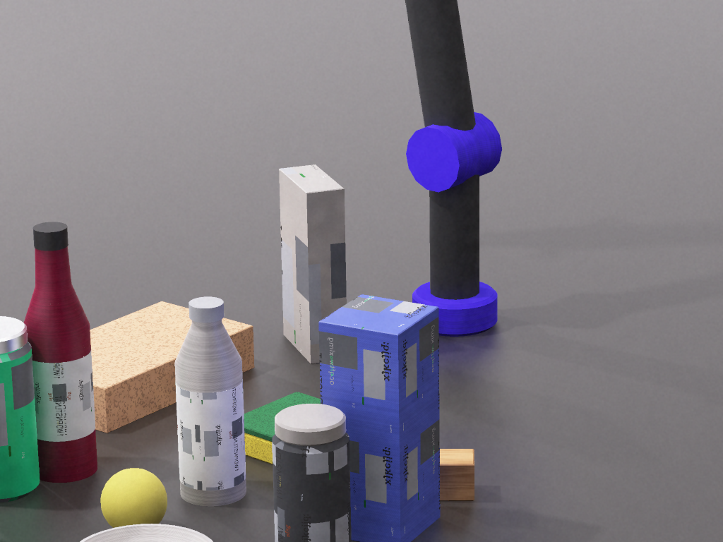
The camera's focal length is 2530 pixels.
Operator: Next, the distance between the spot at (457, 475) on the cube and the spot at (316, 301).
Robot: I get 0.37 meters.
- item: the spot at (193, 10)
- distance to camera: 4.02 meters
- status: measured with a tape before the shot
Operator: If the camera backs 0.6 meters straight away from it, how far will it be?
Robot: That comes to 4.62 meters.
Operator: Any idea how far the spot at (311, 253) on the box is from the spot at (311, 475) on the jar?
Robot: 0.49 meters
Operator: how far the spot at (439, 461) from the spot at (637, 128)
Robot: It comes to 1.26 meters.
